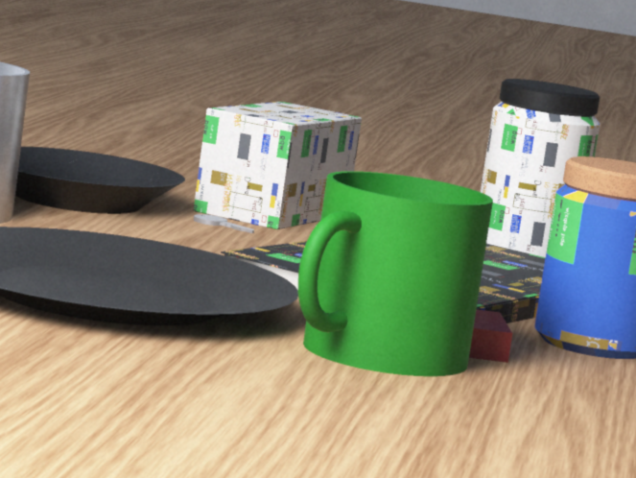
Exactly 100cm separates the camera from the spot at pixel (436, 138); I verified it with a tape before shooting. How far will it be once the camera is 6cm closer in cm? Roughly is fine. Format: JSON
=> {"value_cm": 94}
